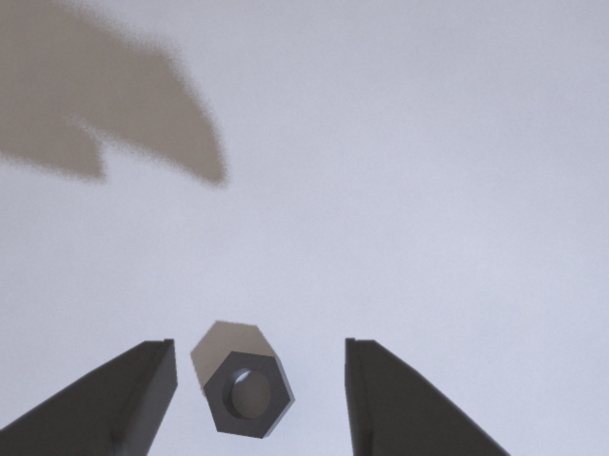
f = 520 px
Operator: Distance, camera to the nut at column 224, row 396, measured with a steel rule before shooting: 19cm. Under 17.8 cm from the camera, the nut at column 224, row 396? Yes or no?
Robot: No.
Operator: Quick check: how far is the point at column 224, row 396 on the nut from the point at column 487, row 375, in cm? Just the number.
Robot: 9.9
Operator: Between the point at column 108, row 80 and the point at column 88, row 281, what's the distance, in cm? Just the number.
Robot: 10.1
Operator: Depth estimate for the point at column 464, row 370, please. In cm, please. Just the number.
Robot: 19.6
